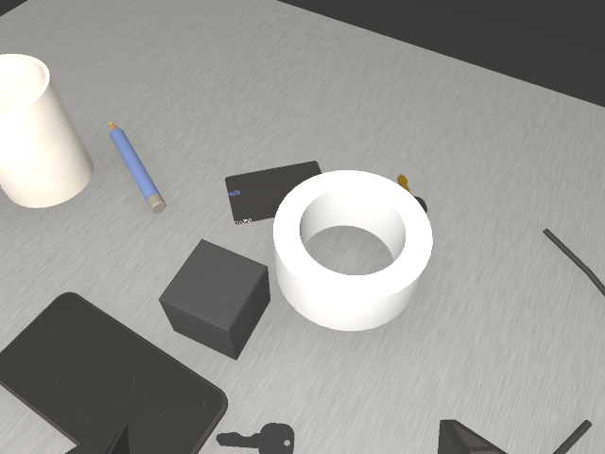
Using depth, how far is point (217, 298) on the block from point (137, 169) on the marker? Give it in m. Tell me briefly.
Somewhere around 0.173 m.

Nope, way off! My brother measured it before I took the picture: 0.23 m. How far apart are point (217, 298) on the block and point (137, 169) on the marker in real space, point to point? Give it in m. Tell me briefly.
No need to estimate: it's 0.23 m.

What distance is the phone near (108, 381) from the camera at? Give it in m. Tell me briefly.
The camera is 0.423 m from the phone near (108, 381).

